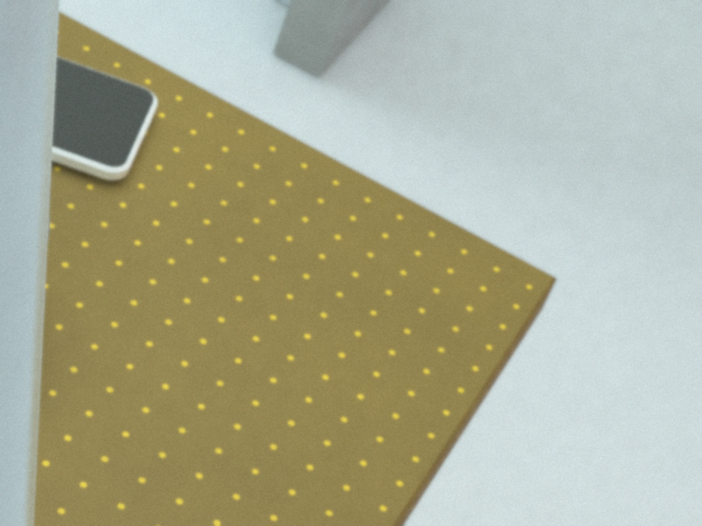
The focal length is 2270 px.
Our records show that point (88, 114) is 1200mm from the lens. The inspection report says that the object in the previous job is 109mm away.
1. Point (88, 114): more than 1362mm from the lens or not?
no
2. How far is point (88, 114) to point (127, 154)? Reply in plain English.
Straight line: 34mm.
